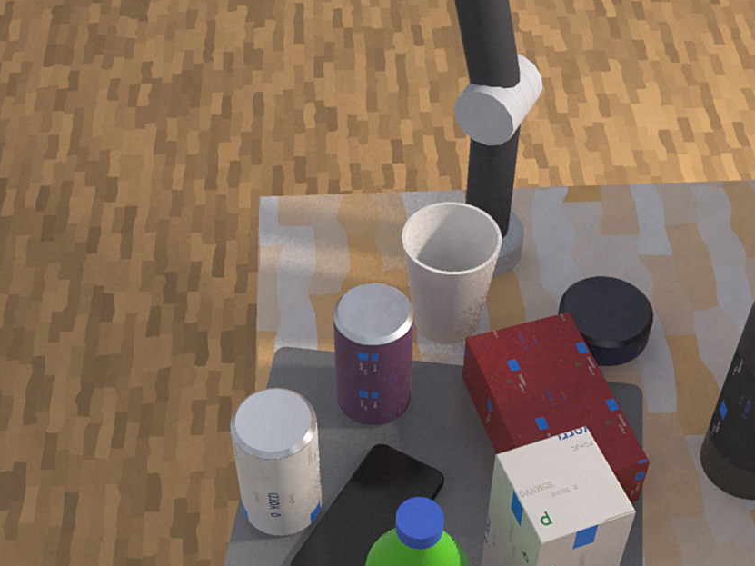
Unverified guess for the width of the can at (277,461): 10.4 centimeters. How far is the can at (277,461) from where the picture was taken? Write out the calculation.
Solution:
Physical size ≈ 6.3 cm
Edge pixels: (237, 466), (318, 457)
Size in pixels = √((318 − 237)² + (466 − 457)²) = 81 px
Focal length ≈ 1240 px
Depth = focal length × physical size / size in pixels = 1240 × 6.3 / 81 = 96.4 cm
